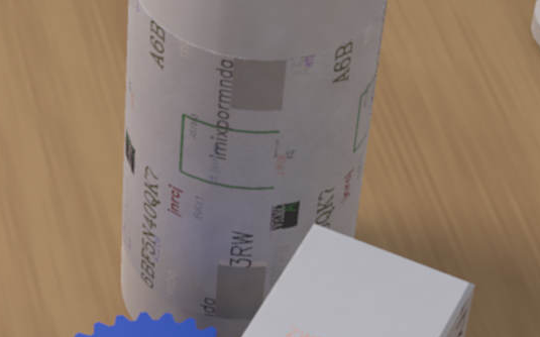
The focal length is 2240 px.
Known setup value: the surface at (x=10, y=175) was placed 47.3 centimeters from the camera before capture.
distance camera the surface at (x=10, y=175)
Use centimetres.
47.3 centimeters
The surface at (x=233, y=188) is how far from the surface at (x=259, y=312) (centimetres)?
approx. 5.3 centimeters
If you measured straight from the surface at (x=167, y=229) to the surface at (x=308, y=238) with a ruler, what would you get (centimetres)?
approx. 5.7 centimeters
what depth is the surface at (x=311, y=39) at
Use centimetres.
approx. 38 centimeters
